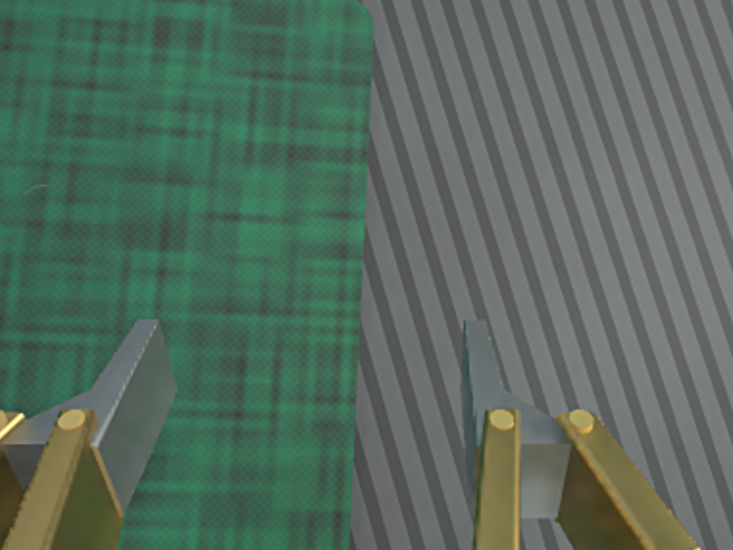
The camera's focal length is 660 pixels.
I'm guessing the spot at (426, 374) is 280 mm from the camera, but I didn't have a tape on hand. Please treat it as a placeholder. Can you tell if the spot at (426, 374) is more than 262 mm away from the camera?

nope

